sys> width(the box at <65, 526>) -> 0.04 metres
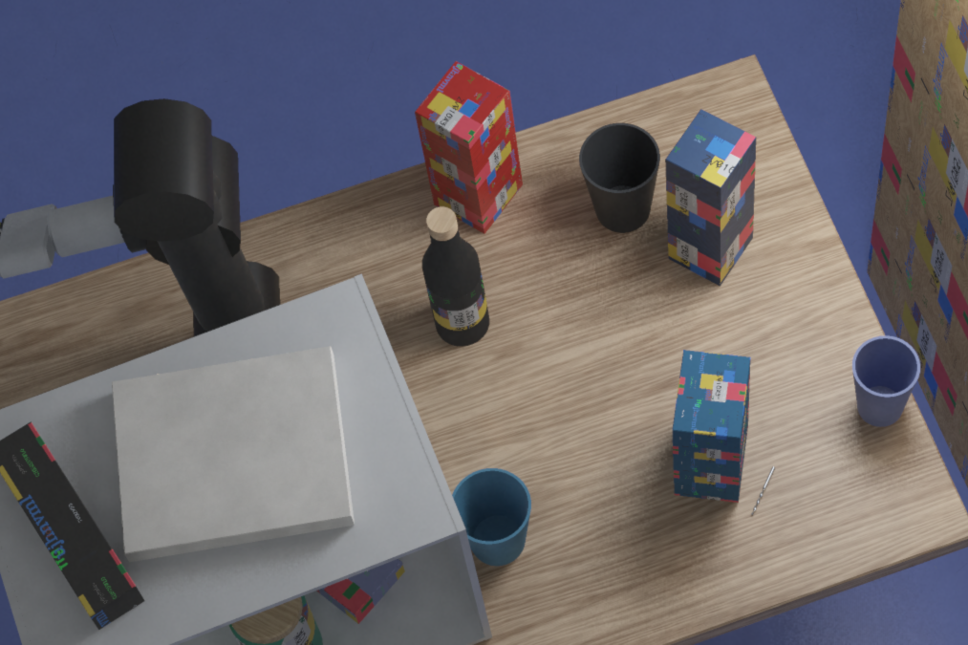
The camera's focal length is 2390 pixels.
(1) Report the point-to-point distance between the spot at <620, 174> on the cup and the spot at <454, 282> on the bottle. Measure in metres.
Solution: 0.25 metres
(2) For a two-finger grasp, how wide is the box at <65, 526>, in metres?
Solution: 0.04 metres
